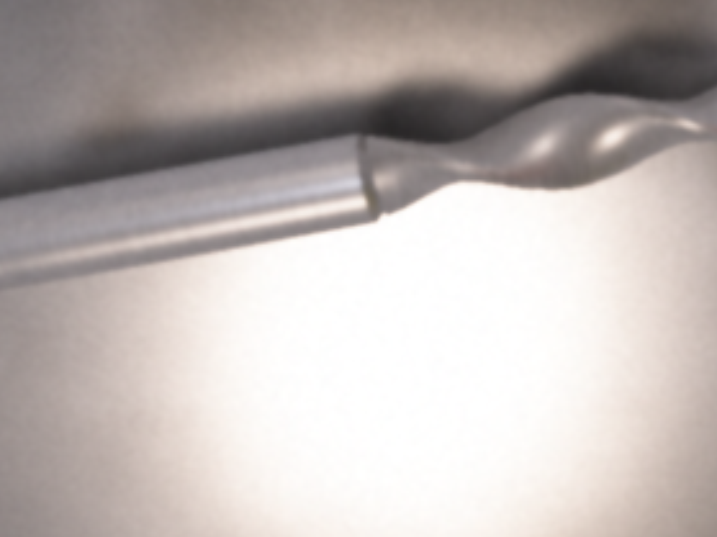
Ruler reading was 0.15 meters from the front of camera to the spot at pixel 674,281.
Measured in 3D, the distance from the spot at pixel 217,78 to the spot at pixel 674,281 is 0.059 meters.
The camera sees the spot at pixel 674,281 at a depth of 0.15 meters.
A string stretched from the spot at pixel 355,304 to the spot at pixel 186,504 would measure 0.04 meters.
